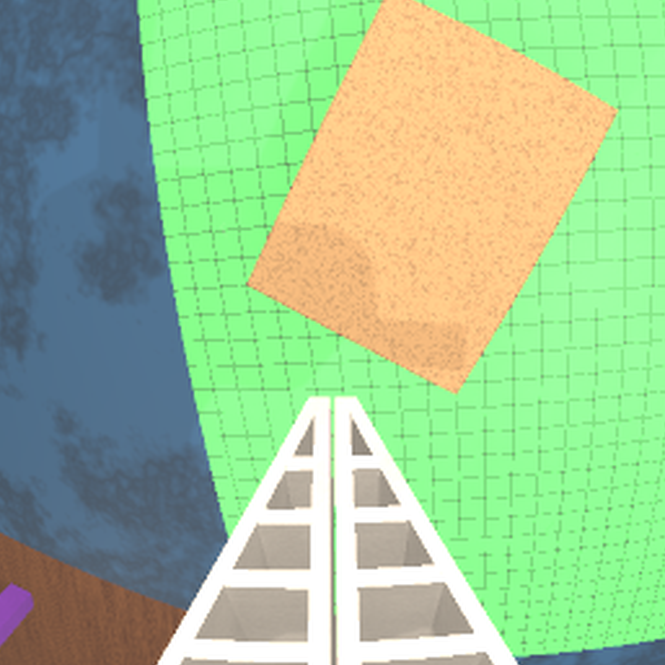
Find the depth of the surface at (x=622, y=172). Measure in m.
0.201 meters

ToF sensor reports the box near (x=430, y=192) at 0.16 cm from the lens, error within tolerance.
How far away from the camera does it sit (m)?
Roughly 0.16 meters. The 0.16 cm figure must have the wrong number or unit.

